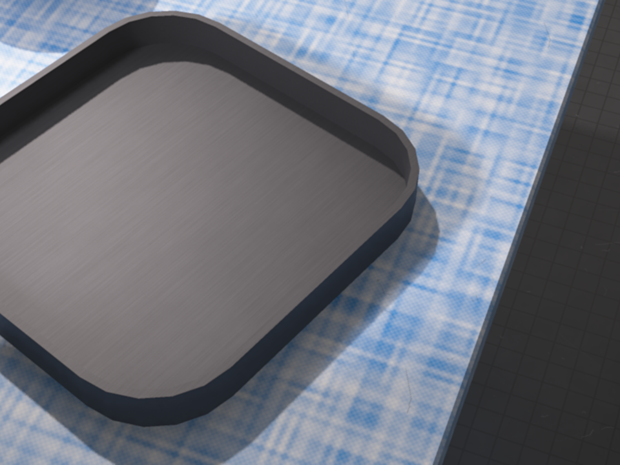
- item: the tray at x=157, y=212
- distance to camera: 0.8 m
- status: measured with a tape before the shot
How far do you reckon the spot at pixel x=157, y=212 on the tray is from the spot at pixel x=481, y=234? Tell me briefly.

Straight line: 0.223 m.

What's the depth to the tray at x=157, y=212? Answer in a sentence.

The stated value is 0.8 m.

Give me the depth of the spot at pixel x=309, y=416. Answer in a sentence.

The depth is 0.699 m.

